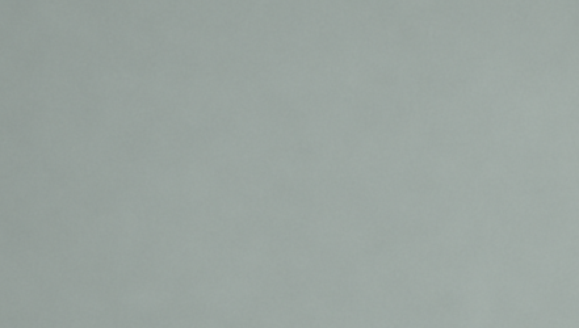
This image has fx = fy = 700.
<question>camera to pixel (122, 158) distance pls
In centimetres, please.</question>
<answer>Approx. 18.2 cm.</answer>
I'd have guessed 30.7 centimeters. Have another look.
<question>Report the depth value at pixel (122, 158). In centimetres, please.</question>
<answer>Approx. 18.2 cm.</answer>
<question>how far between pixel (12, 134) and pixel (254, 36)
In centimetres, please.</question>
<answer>Approx. 6.7 cm.</answer>
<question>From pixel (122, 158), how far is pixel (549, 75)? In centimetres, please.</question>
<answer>Approx. 11.2 cm.</answer>
